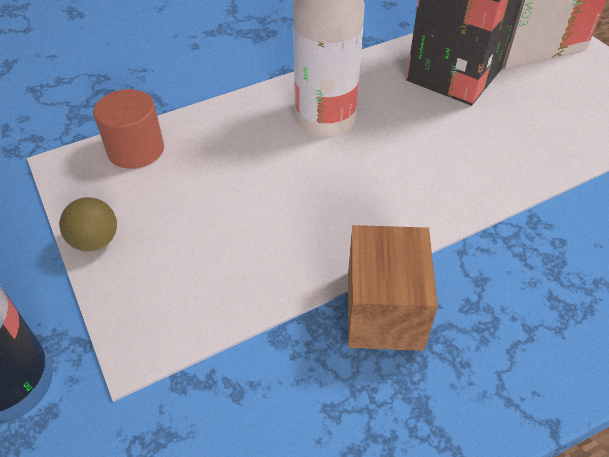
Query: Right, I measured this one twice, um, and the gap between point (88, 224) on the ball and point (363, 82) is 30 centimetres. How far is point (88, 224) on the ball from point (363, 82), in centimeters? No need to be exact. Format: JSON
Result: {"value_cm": 30}
